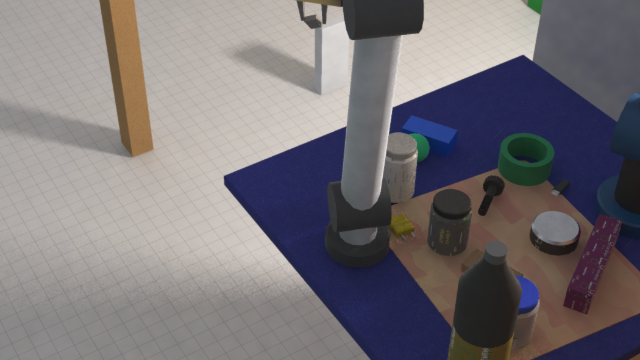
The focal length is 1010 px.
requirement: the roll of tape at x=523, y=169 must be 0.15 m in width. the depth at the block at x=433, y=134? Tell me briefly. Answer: The camera sees the block at x=433, y=134 at a depth of 1.98 m.
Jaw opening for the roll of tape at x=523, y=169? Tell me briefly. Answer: Measured across, the roll of tape at x=523, y=169 comes to 0.1 m.
